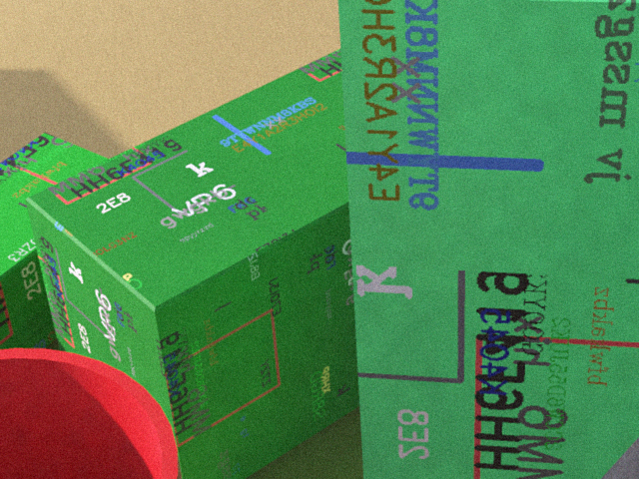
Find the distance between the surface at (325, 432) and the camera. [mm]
430 millimeters

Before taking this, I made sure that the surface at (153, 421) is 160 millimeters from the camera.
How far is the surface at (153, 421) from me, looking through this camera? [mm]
160 millimeters

